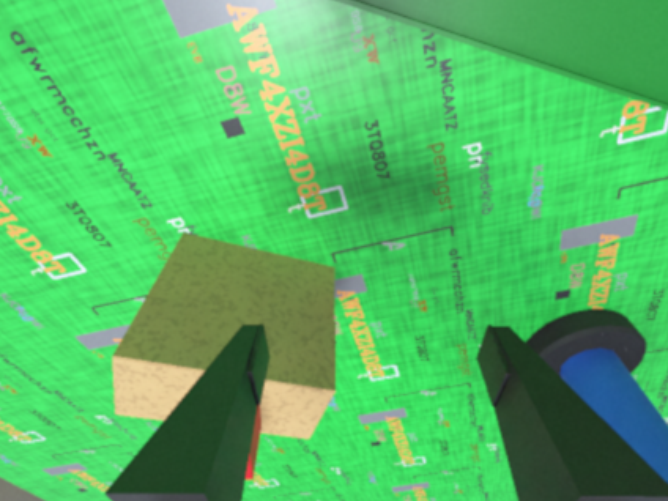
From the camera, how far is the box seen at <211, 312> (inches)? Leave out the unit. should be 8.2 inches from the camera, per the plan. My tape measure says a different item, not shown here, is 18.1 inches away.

7.6

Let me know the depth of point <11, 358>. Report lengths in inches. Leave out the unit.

12.3

